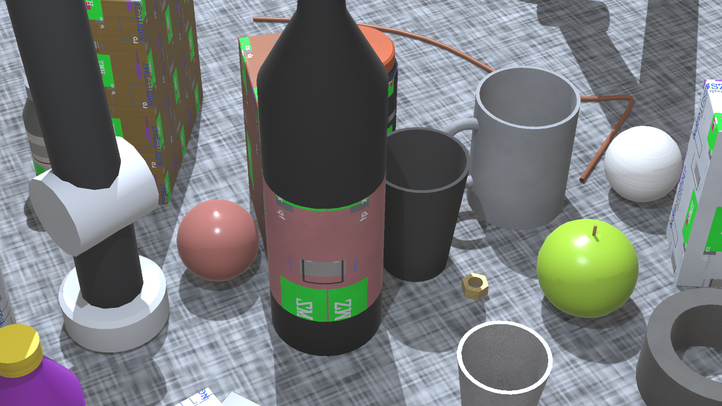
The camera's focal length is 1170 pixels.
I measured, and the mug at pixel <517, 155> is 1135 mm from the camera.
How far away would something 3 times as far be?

3405 mm

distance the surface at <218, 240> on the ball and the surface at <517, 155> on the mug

300 mm

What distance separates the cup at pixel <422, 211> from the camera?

1066 mm

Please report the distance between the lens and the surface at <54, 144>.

939 mm

